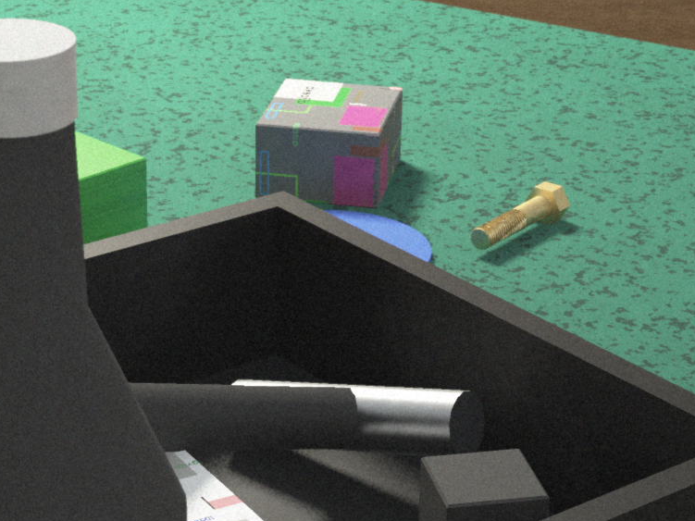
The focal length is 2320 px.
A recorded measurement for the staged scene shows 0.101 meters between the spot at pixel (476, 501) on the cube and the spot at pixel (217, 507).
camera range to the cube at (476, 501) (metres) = 0.838
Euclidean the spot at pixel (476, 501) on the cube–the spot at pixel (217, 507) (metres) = 0.101
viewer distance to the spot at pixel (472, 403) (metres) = 0.898
